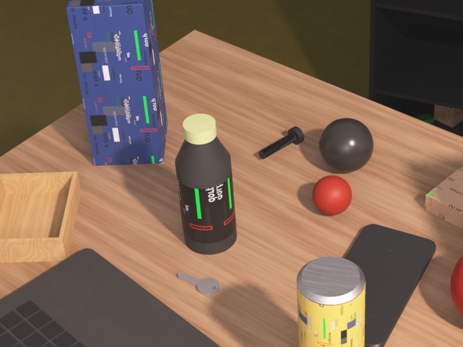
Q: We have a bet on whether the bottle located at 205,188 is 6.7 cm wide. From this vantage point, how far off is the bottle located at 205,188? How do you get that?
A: Physical size ≈ 5.1 cm
Endpoints: (178, 186), (232, 181)
Size in the image = √((232 - 178)² + (186 - 181)²) = 54 px
Focal length ≈ 1120 px
Distance from the camera = focal length · physical size / size in the image = 1120 · 5.1 / 54 = 105.8 cm
